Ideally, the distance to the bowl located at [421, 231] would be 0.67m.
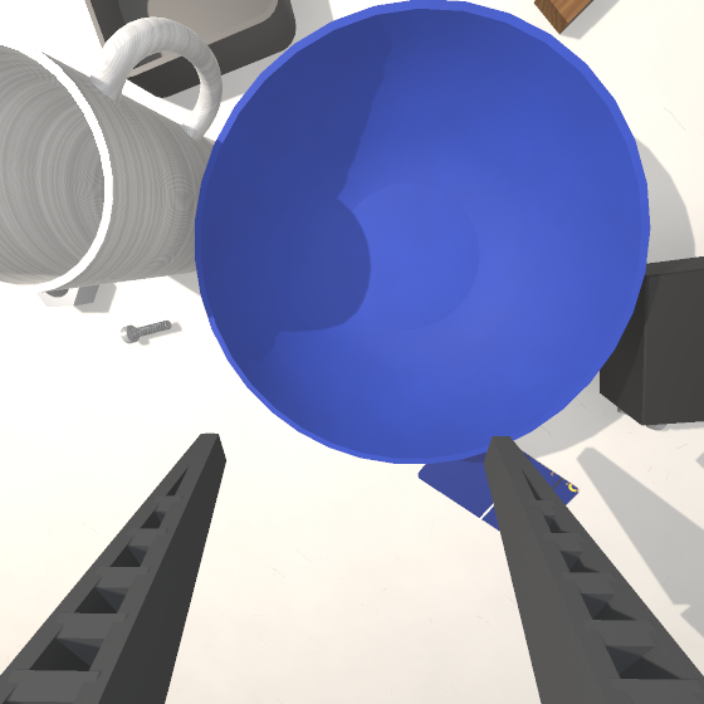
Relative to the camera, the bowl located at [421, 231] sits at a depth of 0.222m.
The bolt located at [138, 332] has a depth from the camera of 0.256m.
